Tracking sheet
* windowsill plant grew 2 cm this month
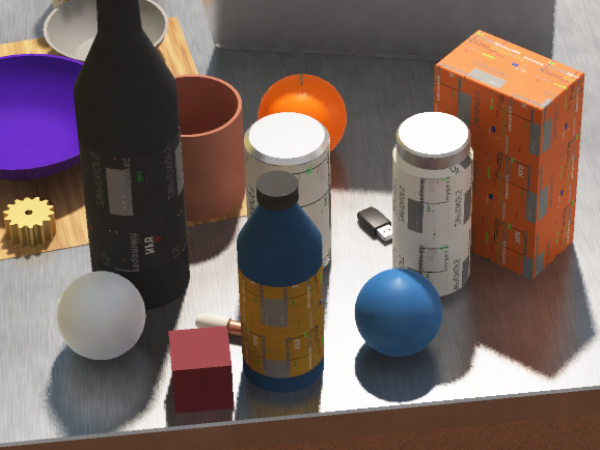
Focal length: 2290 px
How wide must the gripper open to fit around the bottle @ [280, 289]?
6 cm.

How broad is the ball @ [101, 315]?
7 cm.

